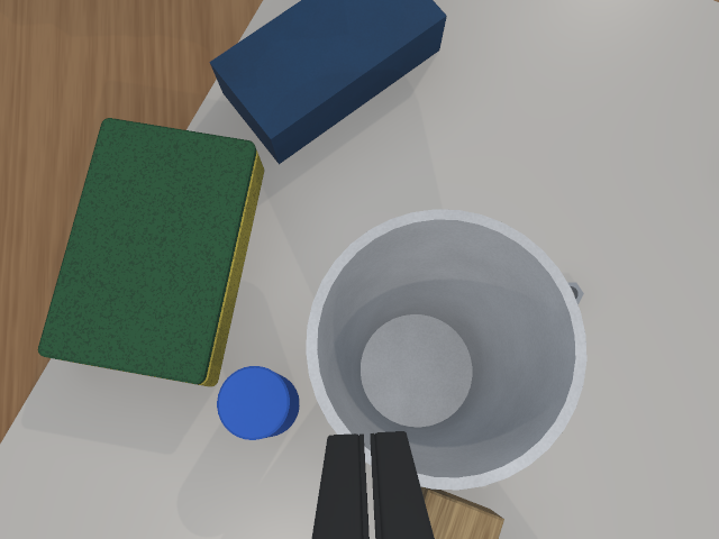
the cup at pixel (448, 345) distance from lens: 27.6 centimetres.
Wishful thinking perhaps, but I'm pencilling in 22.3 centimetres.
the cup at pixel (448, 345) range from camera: 27.6 centimetres.
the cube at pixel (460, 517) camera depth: 23.7 centimetres.
